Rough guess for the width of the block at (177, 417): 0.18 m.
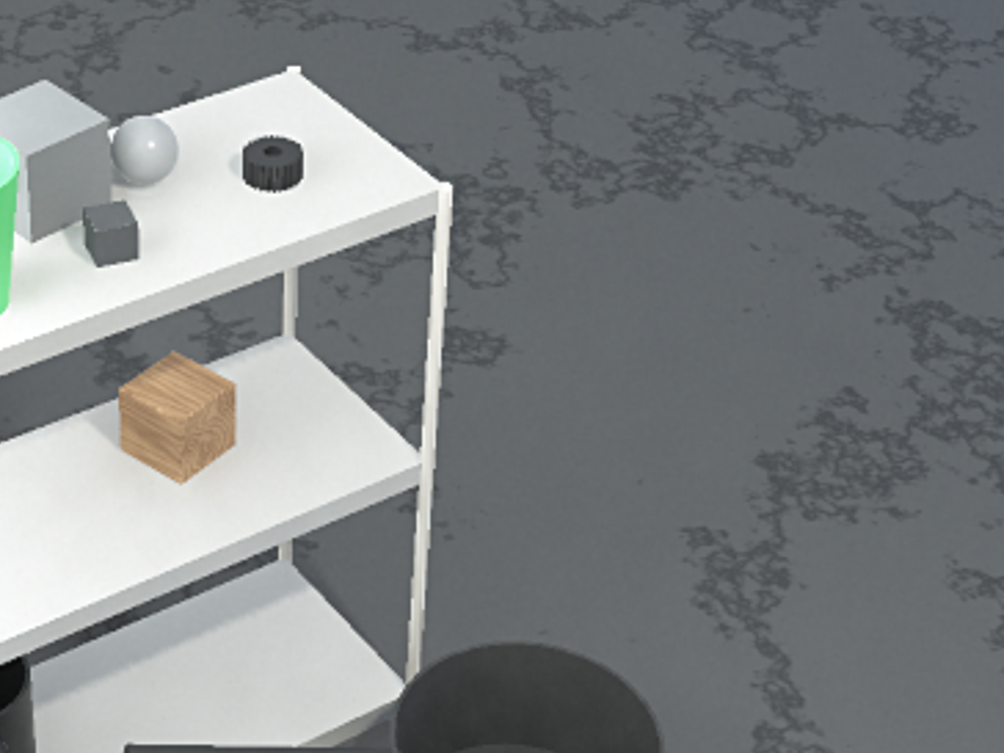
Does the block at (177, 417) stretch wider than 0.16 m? No
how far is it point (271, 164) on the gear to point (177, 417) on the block 0.18 m
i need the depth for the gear 1.29 m
